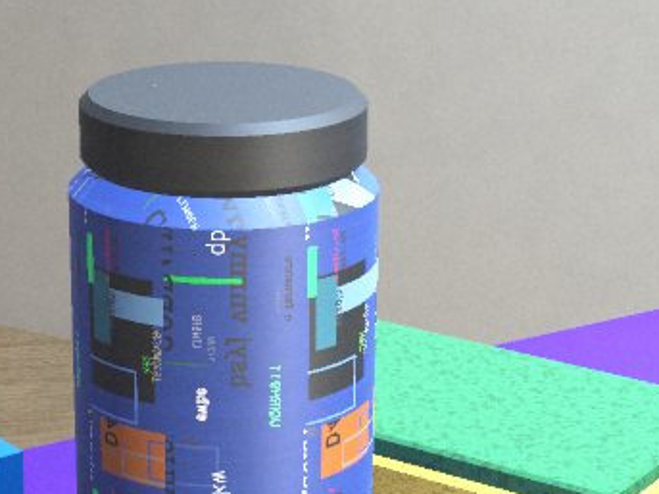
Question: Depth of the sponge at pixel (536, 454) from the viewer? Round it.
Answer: Approx. 20 inches.

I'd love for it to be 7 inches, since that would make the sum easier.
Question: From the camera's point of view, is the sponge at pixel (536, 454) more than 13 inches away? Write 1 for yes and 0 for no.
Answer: 1

